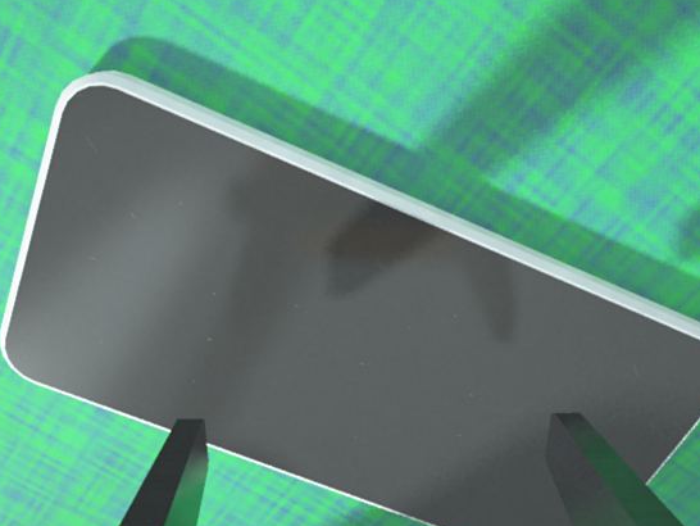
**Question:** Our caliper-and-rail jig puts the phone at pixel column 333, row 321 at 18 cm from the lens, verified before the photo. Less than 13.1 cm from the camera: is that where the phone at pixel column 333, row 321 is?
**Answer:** no

